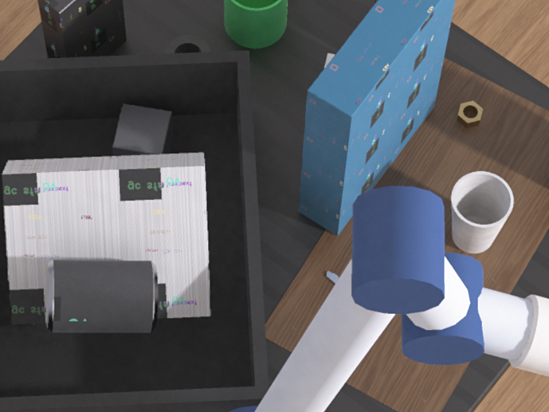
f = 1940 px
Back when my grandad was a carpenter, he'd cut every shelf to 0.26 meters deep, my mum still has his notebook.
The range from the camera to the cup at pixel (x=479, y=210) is 2.14 meters.
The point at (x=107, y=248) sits 2.01 meters from the camera.
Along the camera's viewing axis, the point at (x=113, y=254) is 2.01 meters out.
